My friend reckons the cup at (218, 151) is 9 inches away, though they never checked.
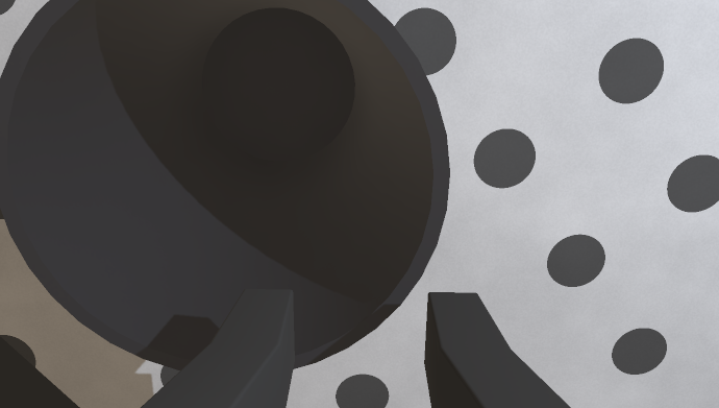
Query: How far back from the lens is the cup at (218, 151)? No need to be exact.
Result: About 8 inches.
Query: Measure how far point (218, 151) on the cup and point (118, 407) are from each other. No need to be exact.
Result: About 5 inches.
